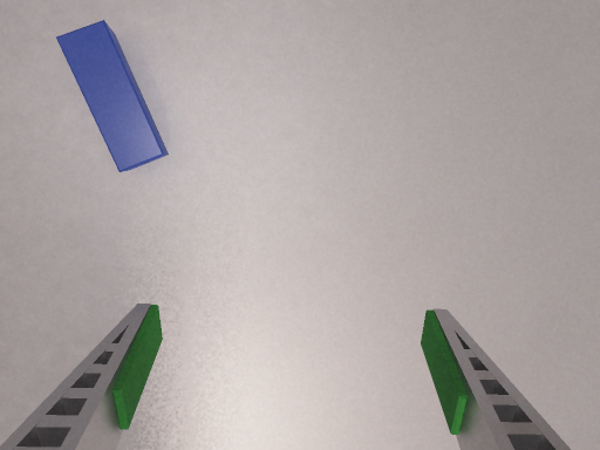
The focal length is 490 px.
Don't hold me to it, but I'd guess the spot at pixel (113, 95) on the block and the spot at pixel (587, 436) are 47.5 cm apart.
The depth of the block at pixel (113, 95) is 22.6 cm.
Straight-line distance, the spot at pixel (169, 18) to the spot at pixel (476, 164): 19.3 cm.
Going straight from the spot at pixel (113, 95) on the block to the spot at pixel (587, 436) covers 37.1 cm.
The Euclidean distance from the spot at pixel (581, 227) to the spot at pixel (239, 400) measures 24.2 cm.
